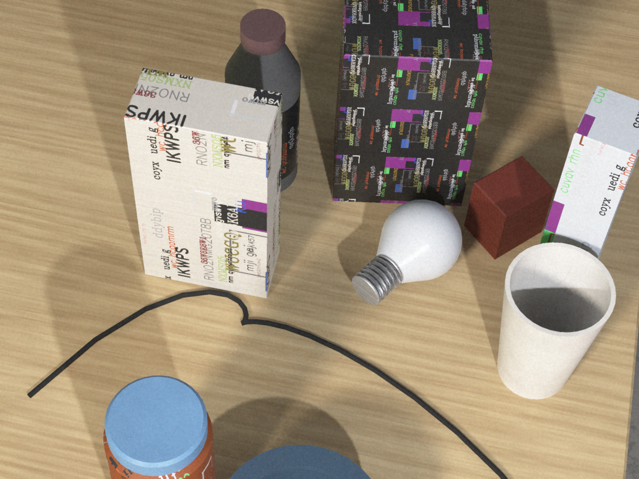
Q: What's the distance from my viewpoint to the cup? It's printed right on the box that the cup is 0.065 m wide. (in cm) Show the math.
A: True size ≈ 6.5 cm (your figure)
Edge pixels: (504, 291), (588, 347)
Size in pixels = √((588 − 504)² + (347 − 291)²) = 101 px
Focal length ≈ 1320 px
Distance = focal length × true size / size in pixels = 1320 × 6.5 / 101 = 85.0 cm
